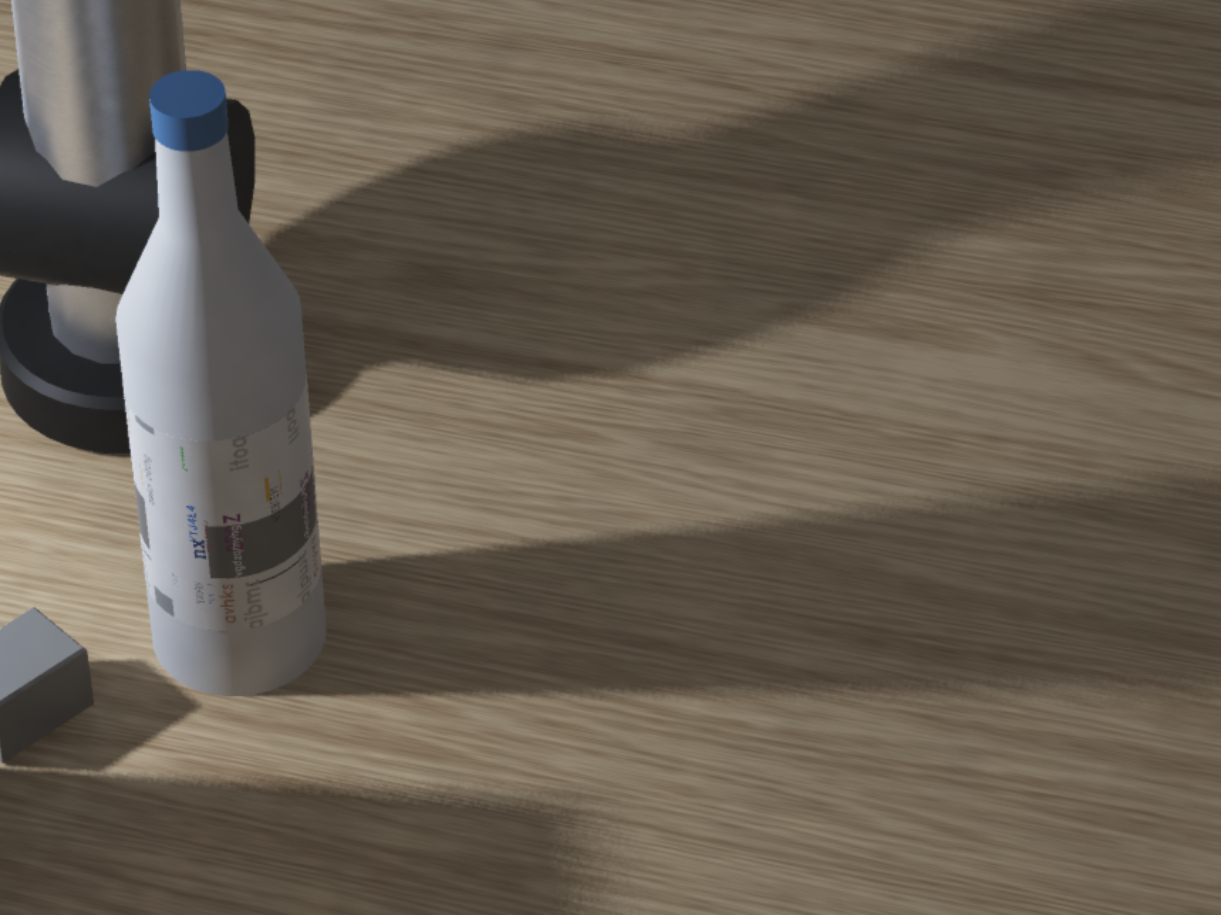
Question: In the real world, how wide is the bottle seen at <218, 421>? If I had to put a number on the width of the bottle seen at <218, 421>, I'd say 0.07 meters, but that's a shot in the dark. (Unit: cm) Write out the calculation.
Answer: Depth ~ 190.0 cm
Endpoints: (124, 393), (306, 372)
Apparent size = sqrt((306 - 124)**2 + (393 - 372)**2) = 183 px
Focal length ~ 4640 px
True size = depth * apparent size / focal length = 190.0 * 183 / 4640 = 7.5 cm
